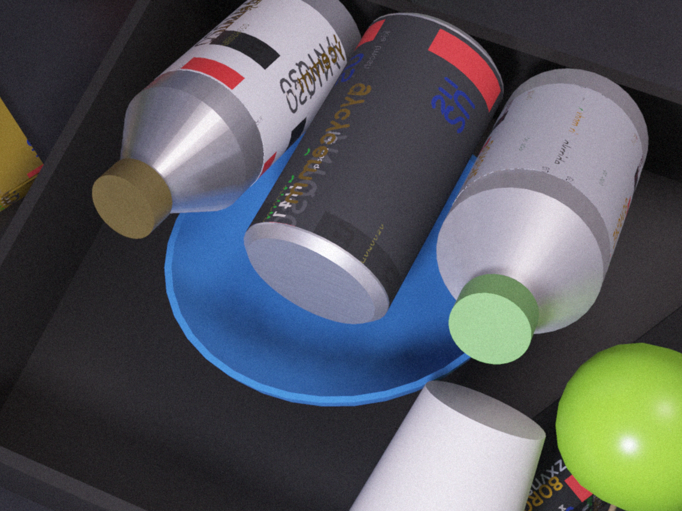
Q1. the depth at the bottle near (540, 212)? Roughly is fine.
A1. 60 centimetres.

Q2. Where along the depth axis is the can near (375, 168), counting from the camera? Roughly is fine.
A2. 66 centimetres.

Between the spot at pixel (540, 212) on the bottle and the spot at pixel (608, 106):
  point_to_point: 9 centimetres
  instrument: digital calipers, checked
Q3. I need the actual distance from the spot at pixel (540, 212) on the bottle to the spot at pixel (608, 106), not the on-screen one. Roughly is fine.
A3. 9 centimetres.

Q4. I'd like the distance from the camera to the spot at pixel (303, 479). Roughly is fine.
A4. 72 centimetres.

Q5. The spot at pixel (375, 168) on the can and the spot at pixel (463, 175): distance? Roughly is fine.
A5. 9 centimetres.

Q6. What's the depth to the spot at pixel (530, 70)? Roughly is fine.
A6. 72 centimetres.

